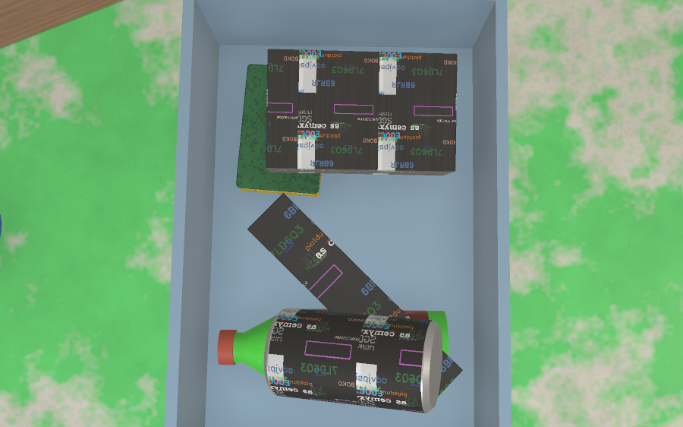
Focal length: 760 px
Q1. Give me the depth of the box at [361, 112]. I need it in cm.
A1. 63

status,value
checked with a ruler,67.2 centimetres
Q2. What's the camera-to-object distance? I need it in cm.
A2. 67.2

